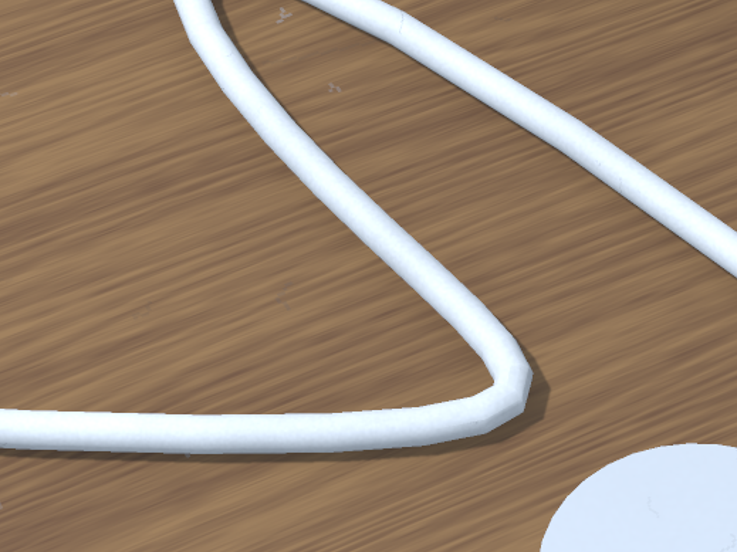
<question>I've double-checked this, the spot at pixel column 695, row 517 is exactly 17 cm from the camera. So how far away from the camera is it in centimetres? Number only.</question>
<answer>17</answer>
